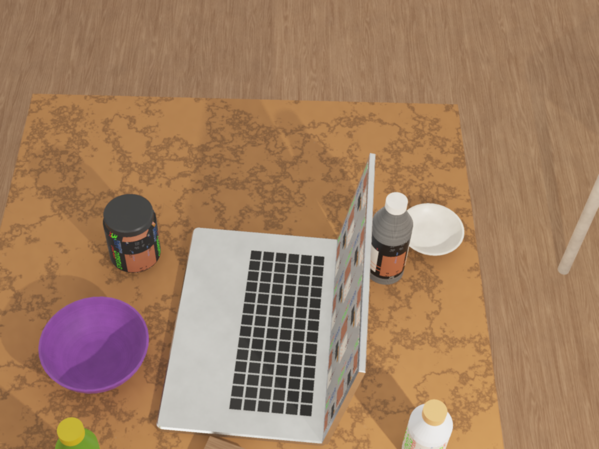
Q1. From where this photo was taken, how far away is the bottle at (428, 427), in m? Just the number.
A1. 1.182

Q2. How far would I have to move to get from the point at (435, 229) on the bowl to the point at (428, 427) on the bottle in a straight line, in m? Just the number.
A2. 0.394

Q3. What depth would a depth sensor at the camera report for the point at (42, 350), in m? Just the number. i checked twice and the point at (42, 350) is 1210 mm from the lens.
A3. 1.21

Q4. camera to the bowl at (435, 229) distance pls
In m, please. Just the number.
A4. 1.393

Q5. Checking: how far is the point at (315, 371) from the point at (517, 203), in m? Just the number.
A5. 1.214

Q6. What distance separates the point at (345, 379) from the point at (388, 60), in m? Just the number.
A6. 1.64

